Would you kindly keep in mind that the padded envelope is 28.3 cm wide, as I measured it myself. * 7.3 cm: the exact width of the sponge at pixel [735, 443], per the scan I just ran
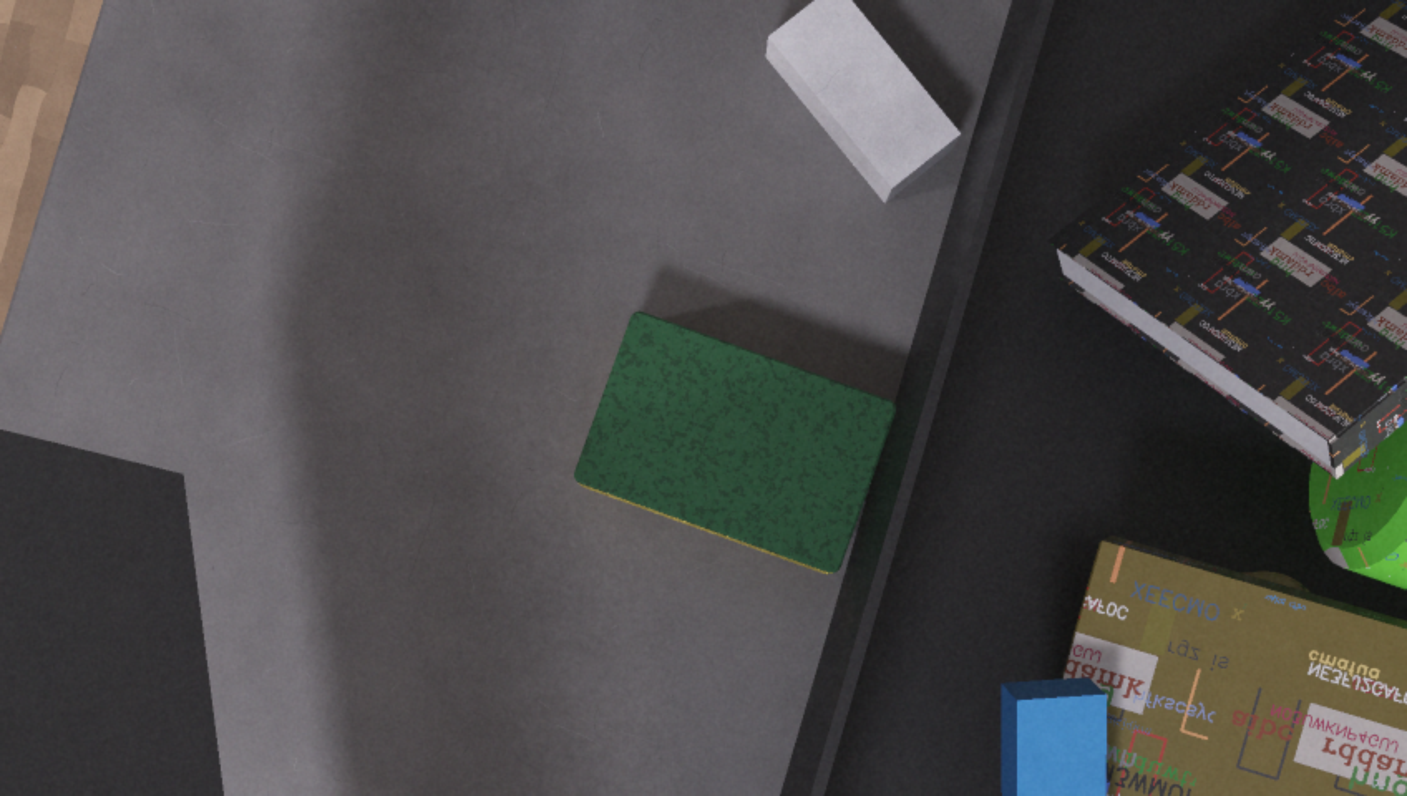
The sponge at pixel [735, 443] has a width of 7.3 cm.
